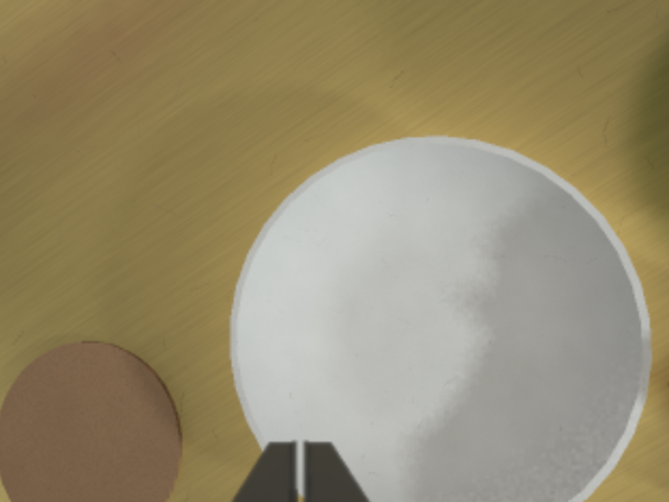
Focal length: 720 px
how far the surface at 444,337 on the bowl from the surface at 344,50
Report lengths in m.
Approx. 0.135 metres
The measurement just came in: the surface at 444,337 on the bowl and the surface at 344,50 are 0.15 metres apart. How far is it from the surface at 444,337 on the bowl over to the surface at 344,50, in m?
0.15 metres
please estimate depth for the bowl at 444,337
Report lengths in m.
Approx. 0.34 metres
